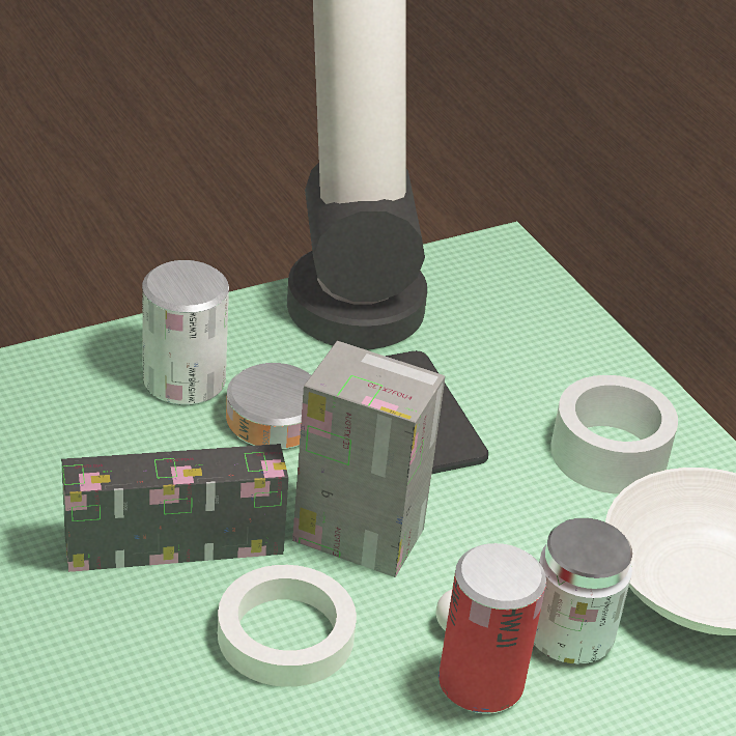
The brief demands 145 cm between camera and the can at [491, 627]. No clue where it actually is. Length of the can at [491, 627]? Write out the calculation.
Distance from the camera: about 130.1 cm
Edges: (478, 712), (506, 544)
Size in the image = sqrt((506 - 478)^2 + (712 - 544)^2) = 170 px
Focal length: about 1760 px
Physical size = distance from the camera * size in the image / focal length = 130.1 * 170 / 1760 = 12.6 cm
